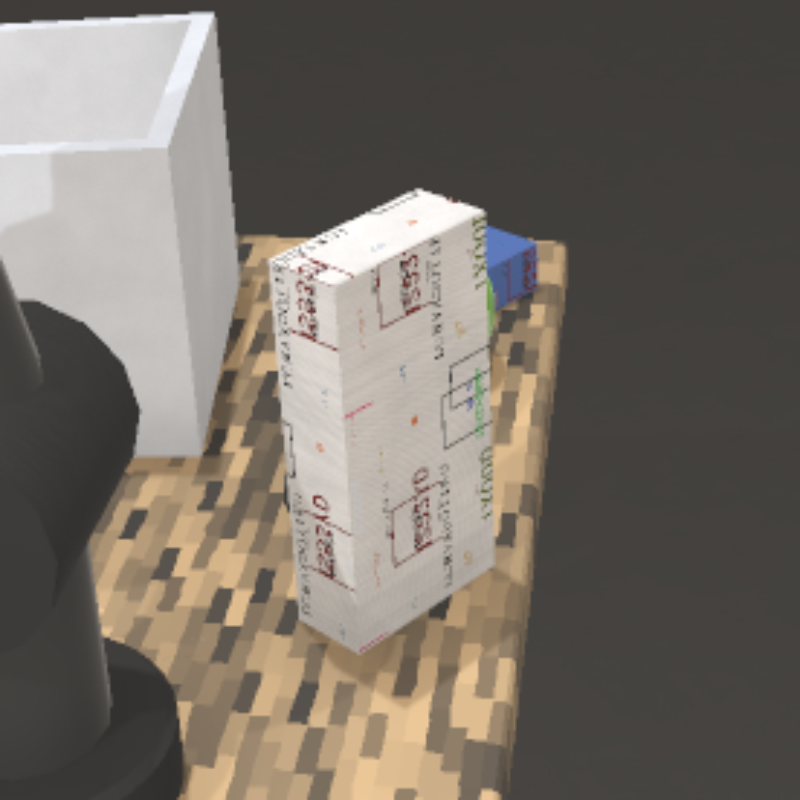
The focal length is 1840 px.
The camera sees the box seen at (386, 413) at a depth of 747 mm.
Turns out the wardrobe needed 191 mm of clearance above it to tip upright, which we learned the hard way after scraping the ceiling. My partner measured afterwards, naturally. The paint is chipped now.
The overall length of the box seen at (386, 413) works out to 184 mm.
